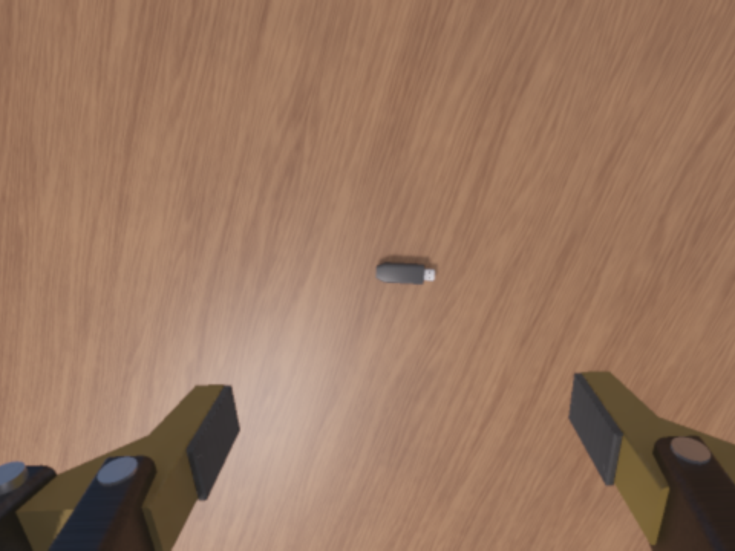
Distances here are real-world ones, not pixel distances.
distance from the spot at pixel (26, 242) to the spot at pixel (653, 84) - 434 mm
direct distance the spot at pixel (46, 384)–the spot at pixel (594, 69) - 460 mm
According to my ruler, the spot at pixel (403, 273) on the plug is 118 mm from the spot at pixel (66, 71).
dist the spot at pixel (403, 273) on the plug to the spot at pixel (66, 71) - 118 mm
